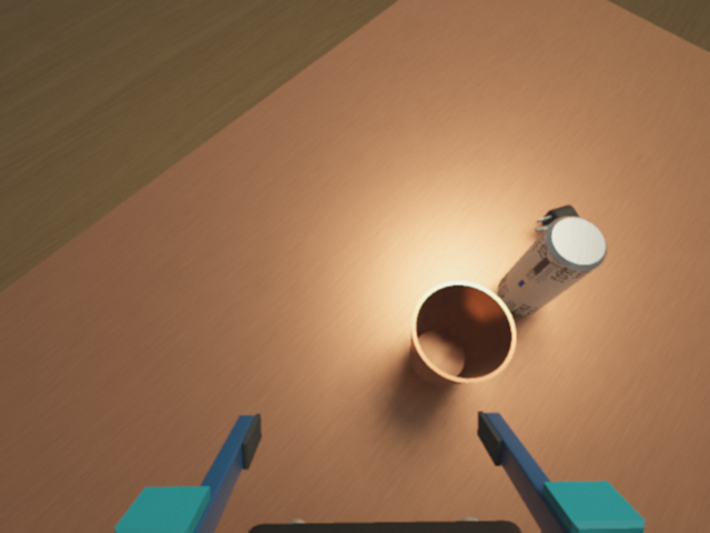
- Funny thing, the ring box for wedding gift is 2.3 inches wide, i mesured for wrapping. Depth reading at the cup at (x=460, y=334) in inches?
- 17.4 inches
